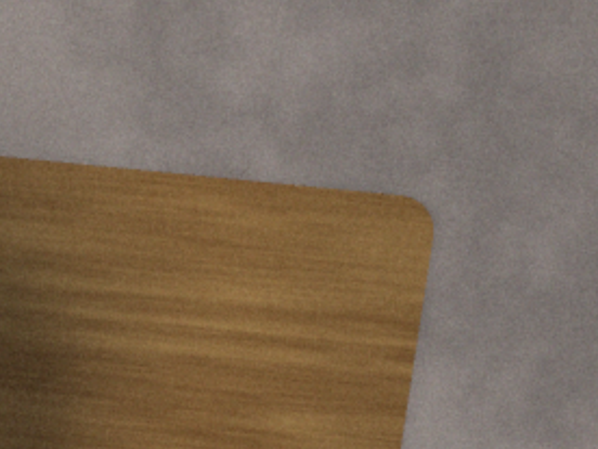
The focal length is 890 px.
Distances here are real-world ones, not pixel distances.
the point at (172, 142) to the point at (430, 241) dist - 62 mm
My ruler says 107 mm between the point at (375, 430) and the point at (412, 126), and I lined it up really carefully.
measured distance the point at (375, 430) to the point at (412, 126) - 107 mm
